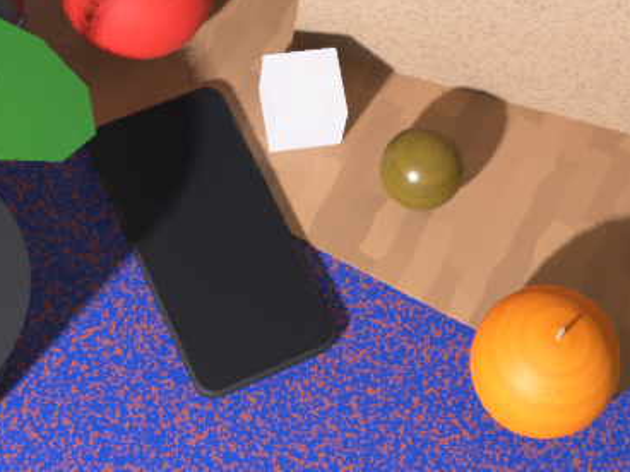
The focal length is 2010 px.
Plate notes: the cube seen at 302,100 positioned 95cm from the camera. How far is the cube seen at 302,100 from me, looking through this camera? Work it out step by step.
Depth = 95.0 cm (as stated)
No estimate is needed, so the answer is 95.0 cm.
